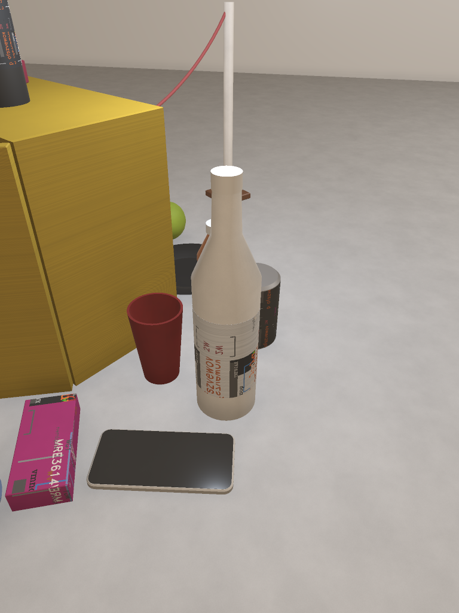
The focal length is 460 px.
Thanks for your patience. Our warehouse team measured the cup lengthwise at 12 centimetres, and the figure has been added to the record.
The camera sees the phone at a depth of 51 centimetres.
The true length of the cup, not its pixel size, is 12 centimetres.
